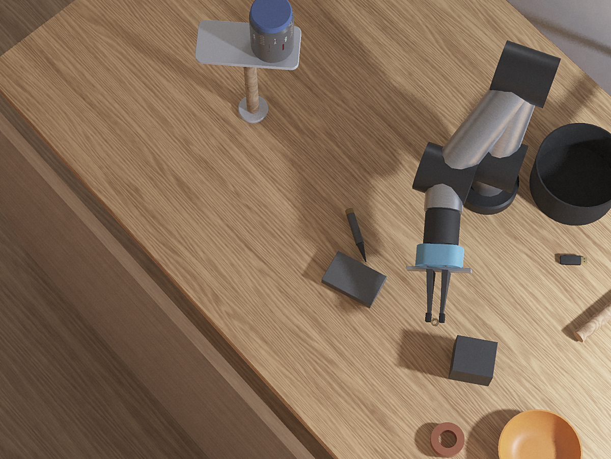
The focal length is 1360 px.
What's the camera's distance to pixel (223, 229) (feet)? 8.3 feet
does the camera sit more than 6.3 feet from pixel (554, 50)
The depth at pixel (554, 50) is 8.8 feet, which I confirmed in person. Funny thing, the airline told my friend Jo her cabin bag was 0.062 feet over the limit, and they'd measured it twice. yes
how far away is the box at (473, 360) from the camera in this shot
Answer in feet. 7.9 feet
